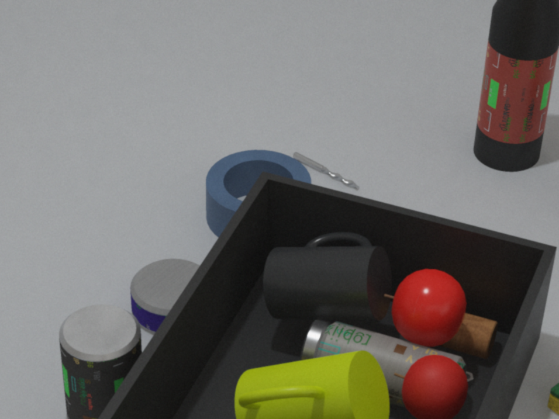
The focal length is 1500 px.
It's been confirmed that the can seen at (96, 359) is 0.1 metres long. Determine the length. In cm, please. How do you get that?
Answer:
Actual size = 10.0 cm (as stated)
No estimate is needed, so the answer is 10.0 cm.
